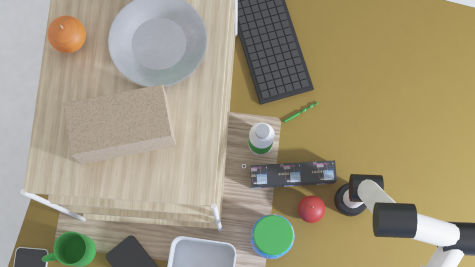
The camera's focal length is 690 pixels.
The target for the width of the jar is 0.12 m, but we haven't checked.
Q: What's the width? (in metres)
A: 0.09
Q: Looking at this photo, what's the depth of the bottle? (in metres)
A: 1.46
